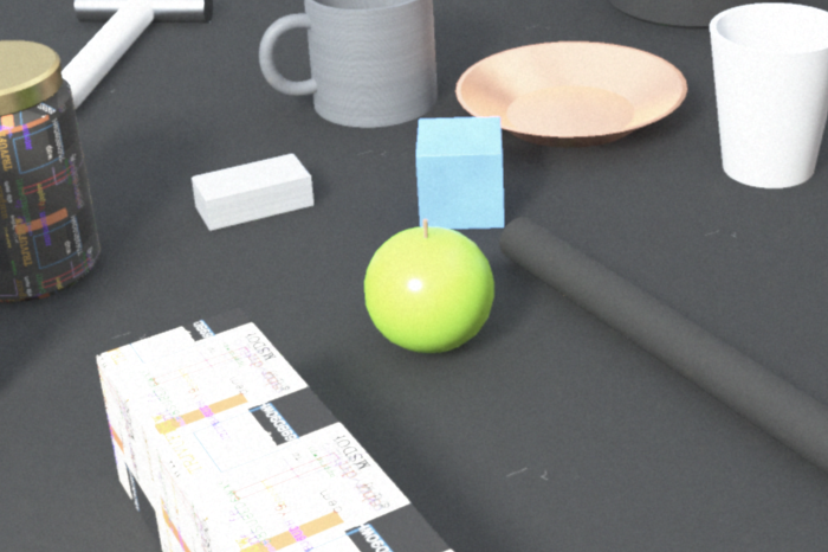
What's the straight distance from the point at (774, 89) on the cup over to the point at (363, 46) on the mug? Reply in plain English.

From the point at (774, 89) on the cup to the point at (363, 46) on the mug it is 27 cm.

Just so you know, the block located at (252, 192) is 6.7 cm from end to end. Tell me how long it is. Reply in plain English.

The span of the block located at (252, 192) along its longest direction is 6.7 cm.

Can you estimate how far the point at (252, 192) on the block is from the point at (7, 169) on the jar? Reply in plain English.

The Euclidean distance from the point at (7, 169) on the jar to the point at (252, 192) on the block measures 14.8 cm.

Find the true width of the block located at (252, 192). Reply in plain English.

In reality, the block located at (252, 192) is 3.3 cm wide.

